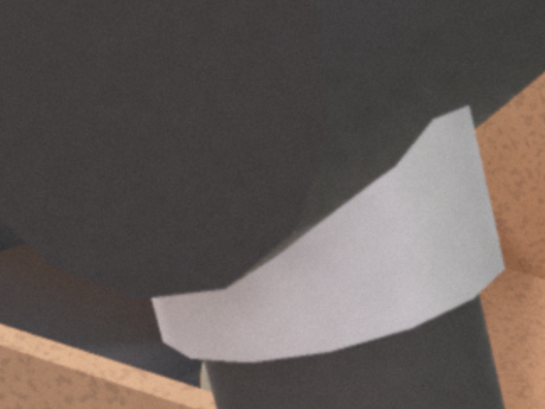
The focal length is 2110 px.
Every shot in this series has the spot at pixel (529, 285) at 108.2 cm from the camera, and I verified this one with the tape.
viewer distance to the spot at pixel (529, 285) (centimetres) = 108.2
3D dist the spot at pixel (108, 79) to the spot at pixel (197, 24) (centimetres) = 2.6
